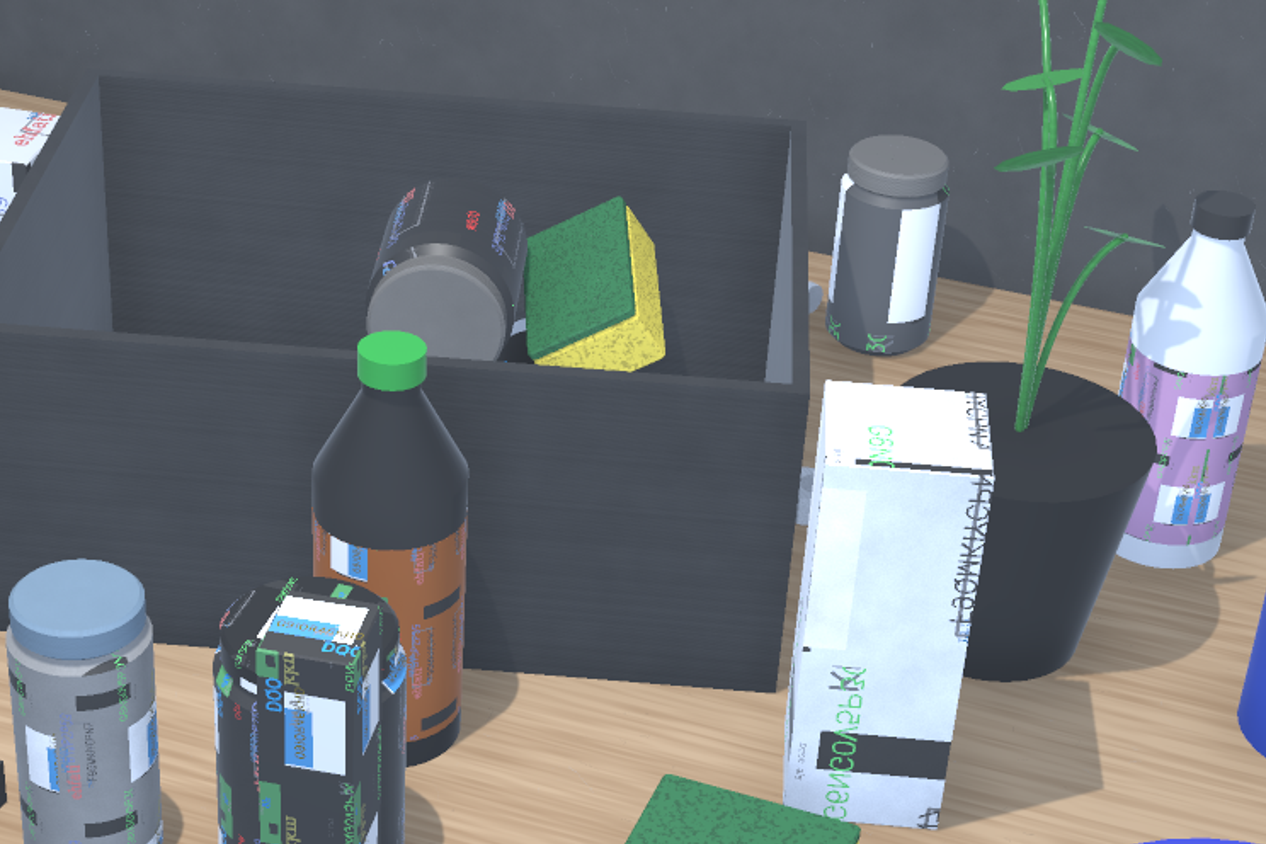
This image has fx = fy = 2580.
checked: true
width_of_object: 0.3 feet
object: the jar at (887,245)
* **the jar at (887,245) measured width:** 0.3 feet
